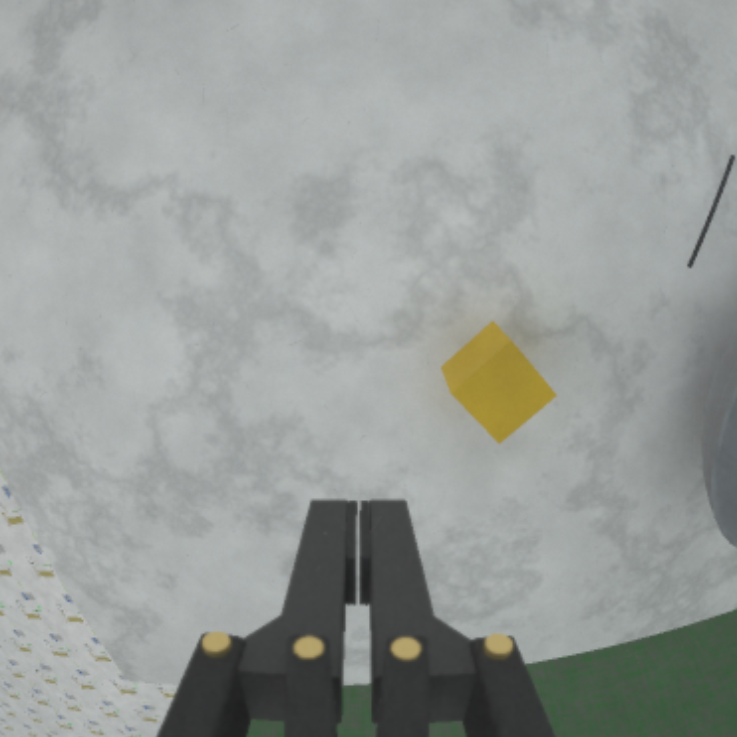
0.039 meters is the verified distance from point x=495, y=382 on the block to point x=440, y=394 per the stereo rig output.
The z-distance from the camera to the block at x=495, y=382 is 0.182 meters.
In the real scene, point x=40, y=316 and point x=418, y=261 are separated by 0.181 meters, point to point.
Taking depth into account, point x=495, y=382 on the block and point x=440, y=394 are 0.039 meters apart.
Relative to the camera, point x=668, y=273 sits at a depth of 0.195 meters.
